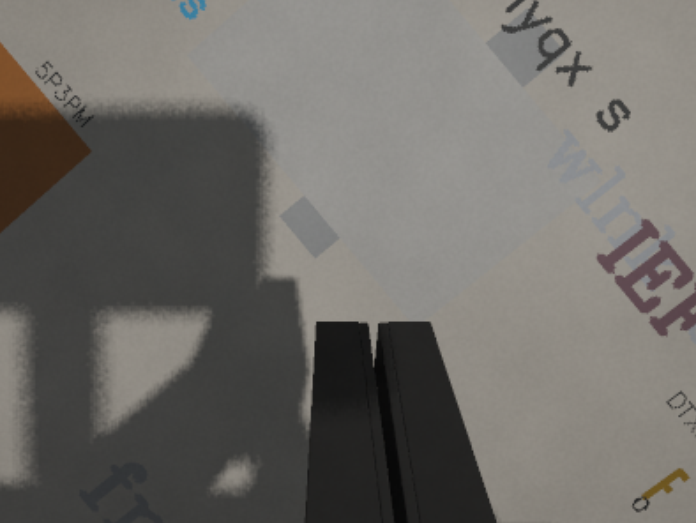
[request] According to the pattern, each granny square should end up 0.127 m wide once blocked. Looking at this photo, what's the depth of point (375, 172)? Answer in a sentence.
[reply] Point (375, 172) sits about 0.144 m away.
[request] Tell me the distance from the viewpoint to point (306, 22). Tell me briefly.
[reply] 0.14 m from the camera.
